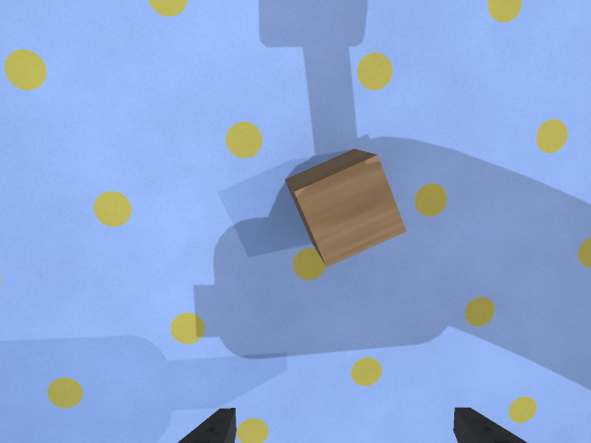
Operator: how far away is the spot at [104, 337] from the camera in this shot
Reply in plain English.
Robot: The camera sees the spot at [104, 337] at a depth of 0.173 meters.
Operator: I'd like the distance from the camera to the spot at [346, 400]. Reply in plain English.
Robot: In camera coordinates, the spot at [346, 400] has a depth of 0.191 meters.
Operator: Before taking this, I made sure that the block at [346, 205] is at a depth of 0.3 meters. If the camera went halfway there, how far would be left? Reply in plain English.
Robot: That would be 0.15 meters.
